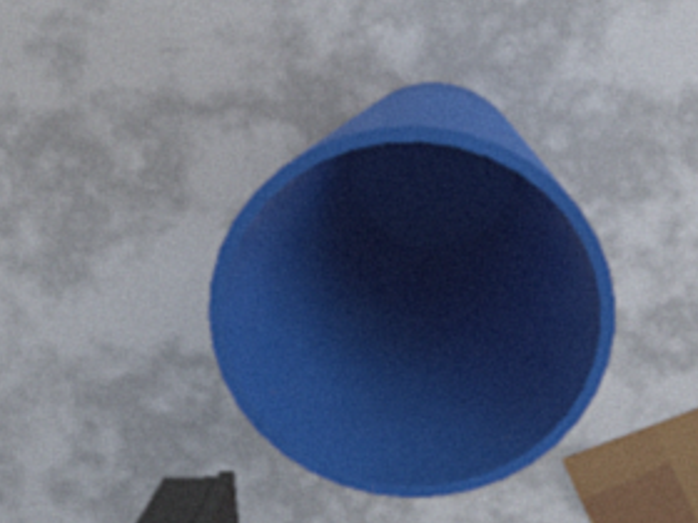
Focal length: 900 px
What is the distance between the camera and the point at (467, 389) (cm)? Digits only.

22.3

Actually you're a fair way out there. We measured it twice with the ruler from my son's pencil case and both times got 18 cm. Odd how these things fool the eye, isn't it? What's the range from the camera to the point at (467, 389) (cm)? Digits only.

18

